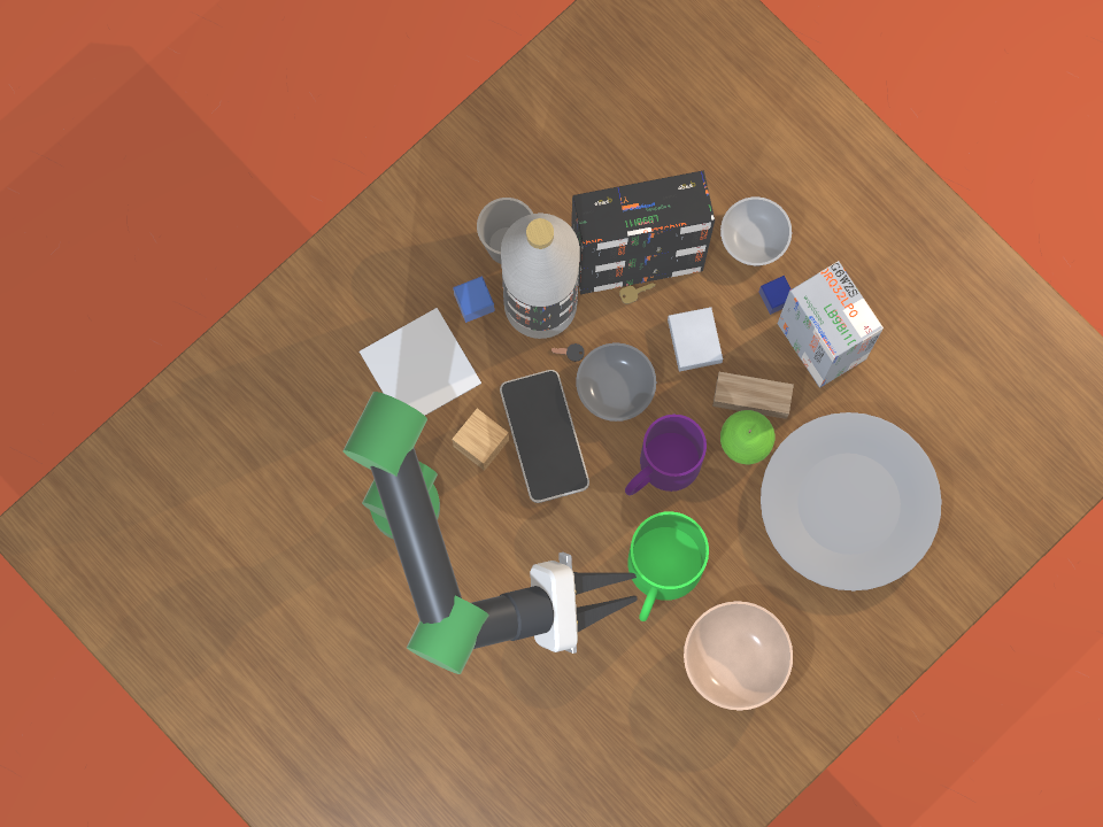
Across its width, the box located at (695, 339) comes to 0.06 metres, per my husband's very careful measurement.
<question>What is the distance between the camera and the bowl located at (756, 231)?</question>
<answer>roughly 3.42 metres</answer>
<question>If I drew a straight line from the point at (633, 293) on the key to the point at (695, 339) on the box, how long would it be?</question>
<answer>roughly 0.11 metres</answer>
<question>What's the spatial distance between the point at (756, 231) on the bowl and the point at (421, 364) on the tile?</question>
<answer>roughly 0.49 metres</answer>
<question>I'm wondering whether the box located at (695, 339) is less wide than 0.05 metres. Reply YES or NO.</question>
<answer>NO</answer>
